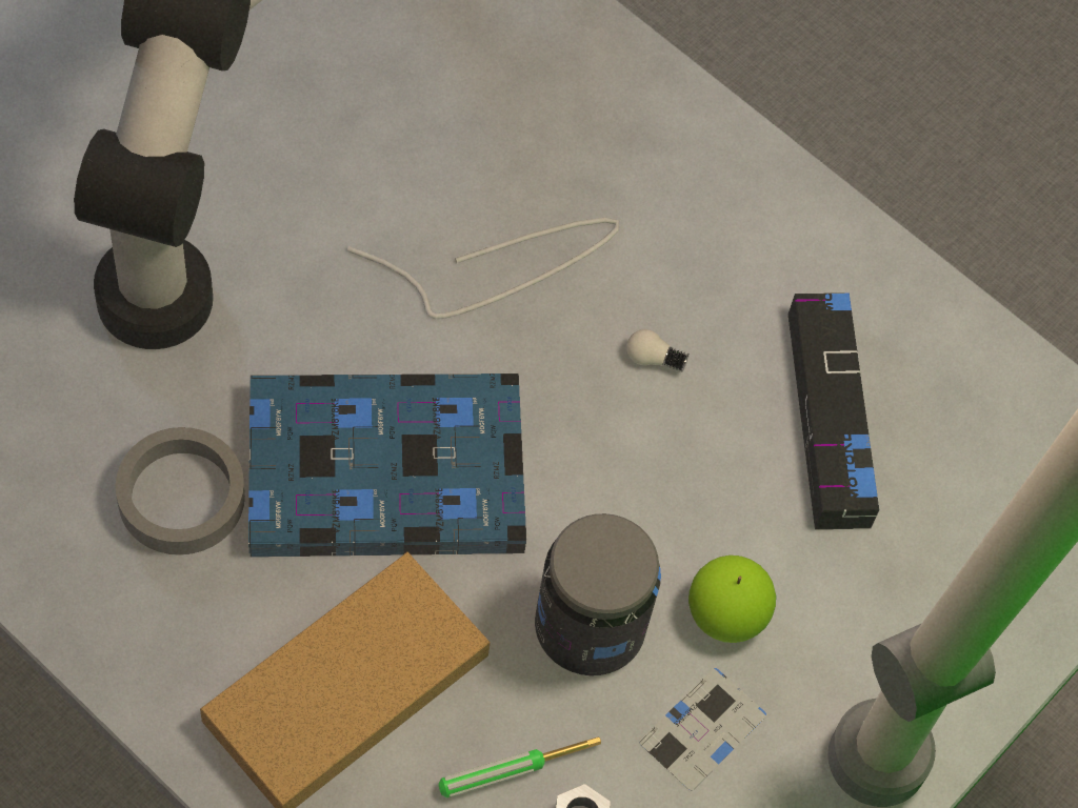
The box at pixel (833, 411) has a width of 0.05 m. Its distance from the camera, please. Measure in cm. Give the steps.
True span = 5.0 cm (your figure)
Endpoints: (800, 414), (865, 406)
Span in the image = √((865 − 800)² + (414 − 406)²) = 65 px
Focal length ≈ 2420 px
Distance from the camera = focal length × true span / span in the image = 2420 × 5.0 / 65 = 186.2 cm
